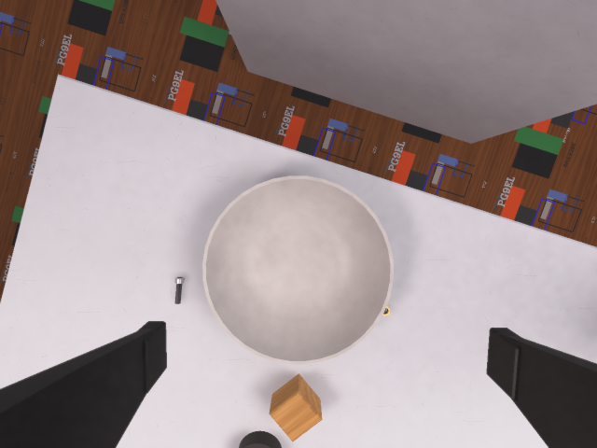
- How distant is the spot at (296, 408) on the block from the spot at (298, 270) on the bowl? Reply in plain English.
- I'd say 129 millimeters.
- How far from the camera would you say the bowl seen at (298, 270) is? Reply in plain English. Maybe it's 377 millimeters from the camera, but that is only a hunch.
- The depth is 351 millimeters.
